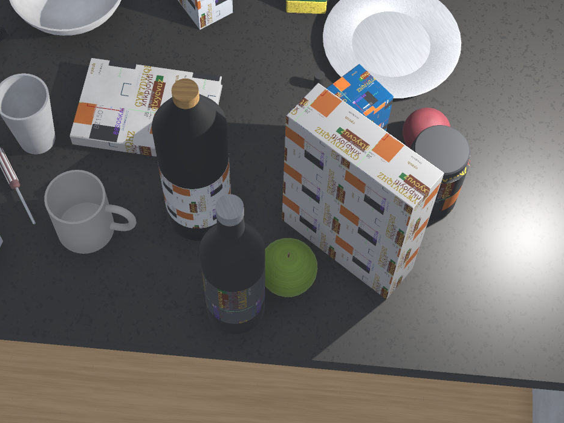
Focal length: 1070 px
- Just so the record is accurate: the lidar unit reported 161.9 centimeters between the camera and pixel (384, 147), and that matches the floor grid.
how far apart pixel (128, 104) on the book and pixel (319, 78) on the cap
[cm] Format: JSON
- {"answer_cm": 36.8}
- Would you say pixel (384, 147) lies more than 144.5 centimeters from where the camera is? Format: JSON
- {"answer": true}
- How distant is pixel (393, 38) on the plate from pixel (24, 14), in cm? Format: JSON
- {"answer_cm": 73.1}
